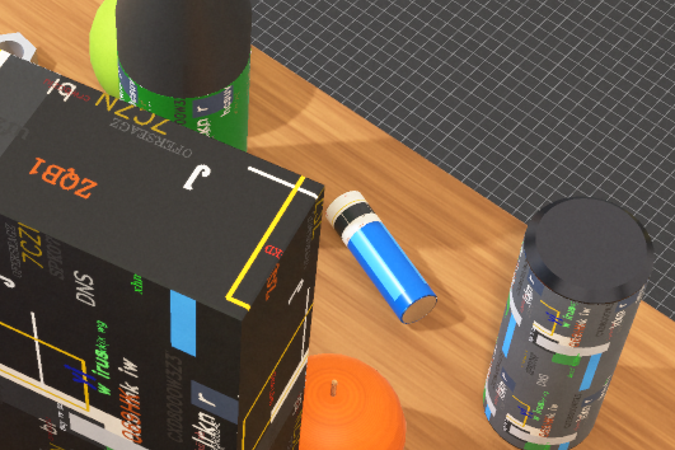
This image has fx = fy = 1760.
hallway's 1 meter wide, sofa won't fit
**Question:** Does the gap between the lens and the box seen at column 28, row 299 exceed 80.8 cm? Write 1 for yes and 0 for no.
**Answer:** 0

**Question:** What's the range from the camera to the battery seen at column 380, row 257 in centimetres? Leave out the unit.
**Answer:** 84.6

